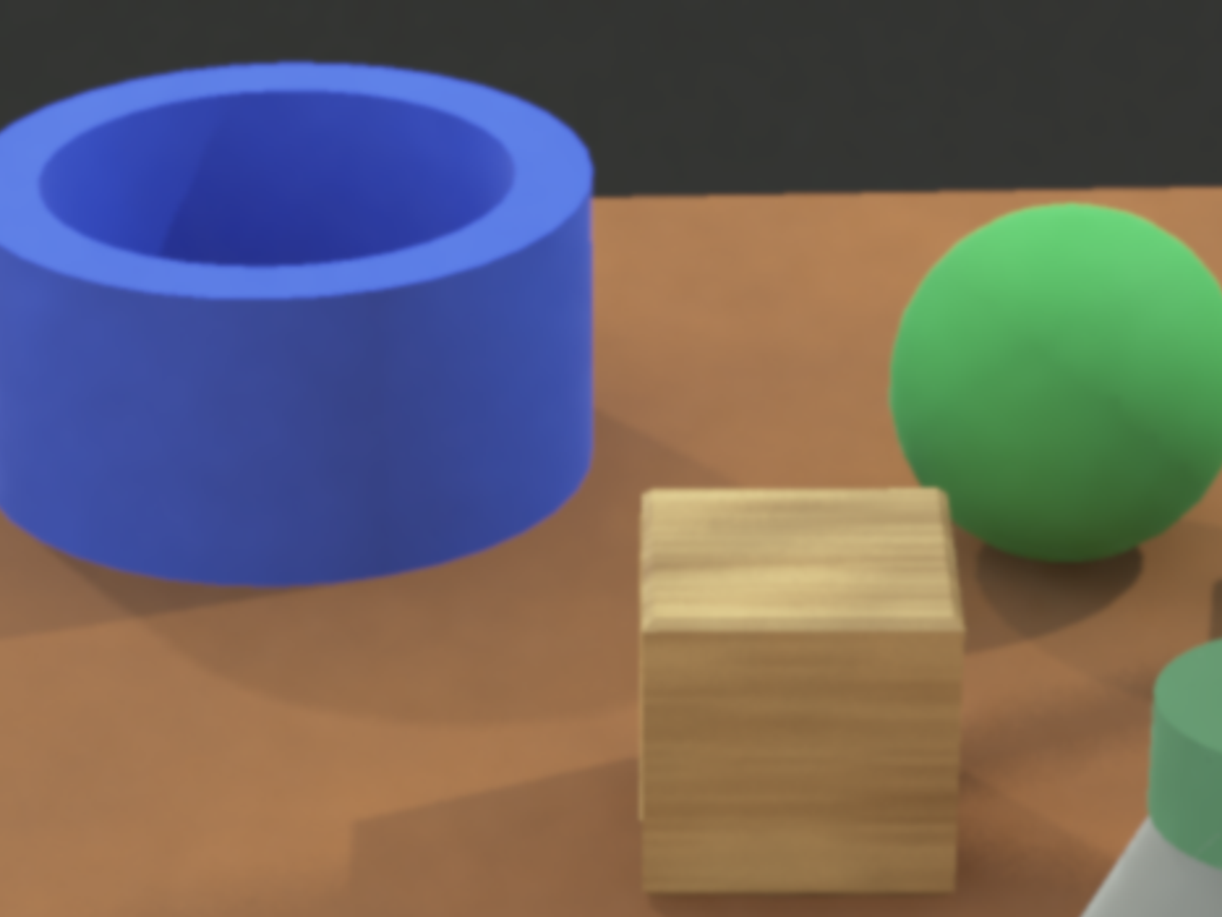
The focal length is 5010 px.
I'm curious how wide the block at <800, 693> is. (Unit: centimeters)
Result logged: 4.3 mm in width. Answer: About 4.3 cm, going by the photo. Is 4.3 mm a typo?
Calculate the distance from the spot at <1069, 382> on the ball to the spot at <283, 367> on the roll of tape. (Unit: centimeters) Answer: Roughly 11.8 cm
